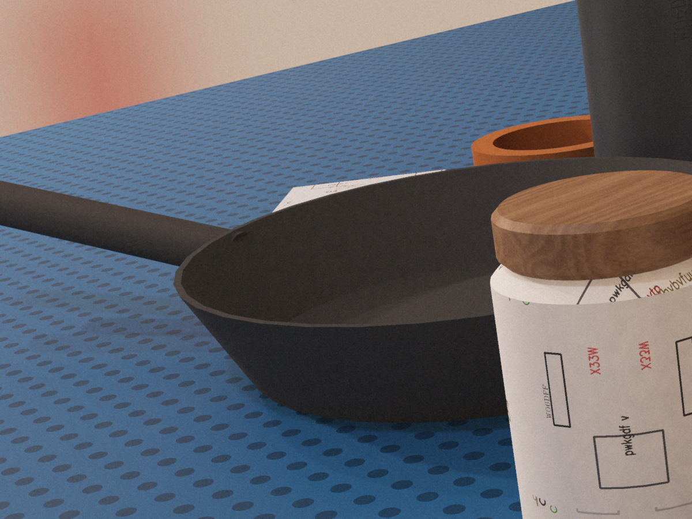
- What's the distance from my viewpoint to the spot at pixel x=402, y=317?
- The depth at the spot at pixel x=402, y=317 is 0.666m.
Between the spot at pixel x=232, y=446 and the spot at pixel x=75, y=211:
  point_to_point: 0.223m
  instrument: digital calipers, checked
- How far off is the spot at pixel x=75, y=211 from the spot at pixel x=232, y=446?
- As the crow flies, the spot at pixel x=232, y=446 to the spot at pixel x=75, y=211 is 0.223m.
